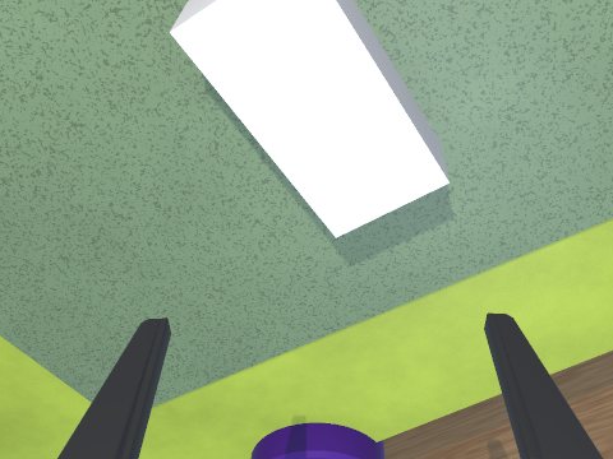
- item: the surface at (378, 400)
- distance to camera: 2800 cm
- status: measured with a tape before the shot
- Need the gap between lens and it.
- It looks closer to 38 cm, so I'd double-check that 2800 cm.
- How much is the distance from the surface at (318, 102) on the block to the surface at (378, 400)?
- 22 cm.
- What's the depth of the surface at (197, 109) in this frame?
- 26.2 cm.
